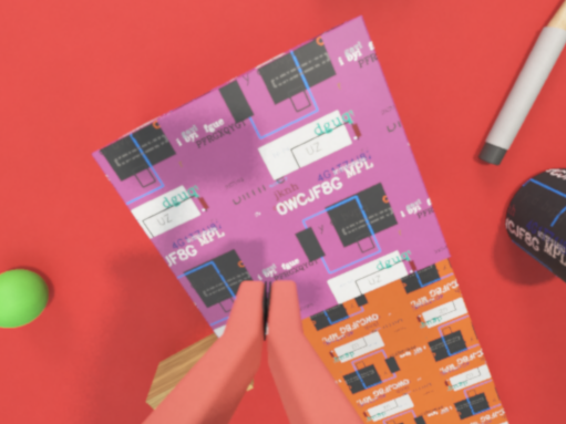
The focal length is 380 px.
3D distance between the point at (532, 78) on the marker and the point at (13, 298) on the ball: 394 mm
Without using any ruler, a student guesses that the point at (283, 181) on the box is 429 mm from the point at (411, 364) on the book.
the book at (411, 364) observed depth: 346 mm
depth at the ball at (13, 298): 276 mm
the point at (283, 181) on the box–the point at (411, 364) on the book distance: 238 mm
